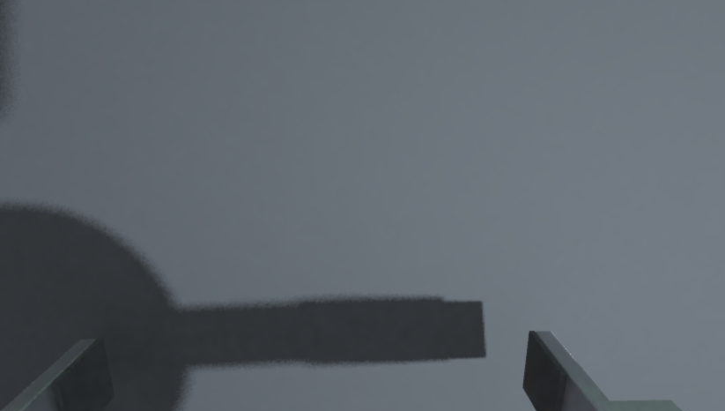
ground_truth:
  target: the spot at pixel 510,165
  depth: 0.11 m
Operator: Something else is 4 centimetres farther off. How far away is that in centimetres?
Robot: 15 centimetres
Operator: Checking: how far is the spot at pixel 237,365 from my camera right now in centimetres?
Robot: 11.3 centimetres
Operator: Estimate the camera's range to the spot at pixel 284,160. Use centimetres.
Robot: 10.5 centimetres
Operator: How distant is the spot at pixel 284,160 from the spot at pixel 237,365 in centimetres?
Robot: 6 centimetres
